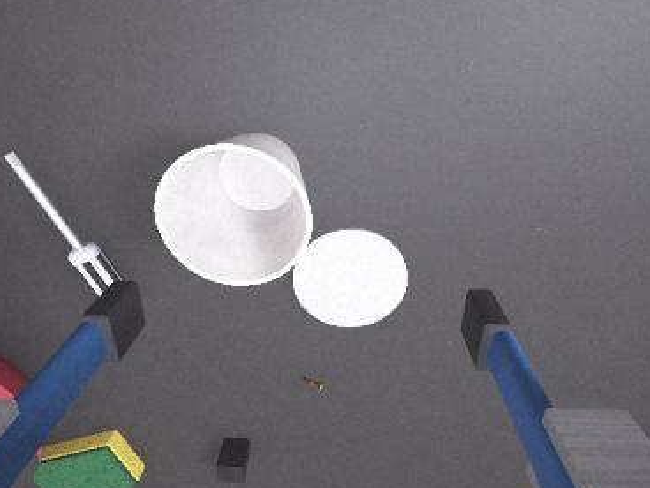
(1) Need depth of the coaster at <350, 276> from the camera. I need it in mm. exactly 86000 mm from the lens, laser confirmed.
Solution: I think there's been a mix-up: it looks like 362 mm, not 86000 mm.
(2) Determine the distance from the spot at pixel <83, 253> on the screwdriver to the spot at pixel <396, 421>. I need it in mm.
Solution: Roughly 337 mm.
